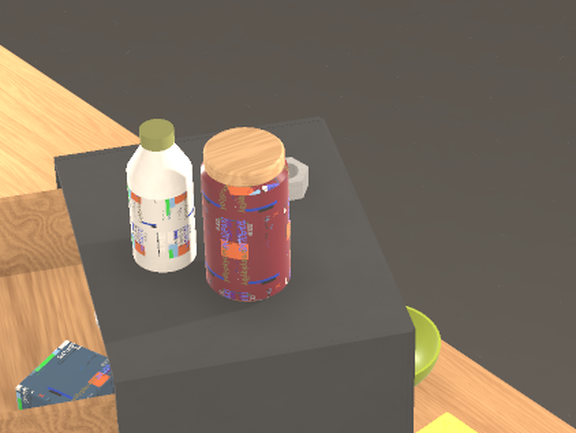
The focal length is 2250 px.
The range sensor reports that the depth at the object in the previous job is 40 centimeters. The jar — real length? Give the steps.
Depth ≈ 193.3 cm
Endpoints: (243, 127), (247, 301)
Size in pixels = sqrt((247 - 243)^2 + (301 - 127)^2) = 174 px
True size = depth * size in pixels / focal length = 193.3 * 174 / 2250 = 14.9 cm
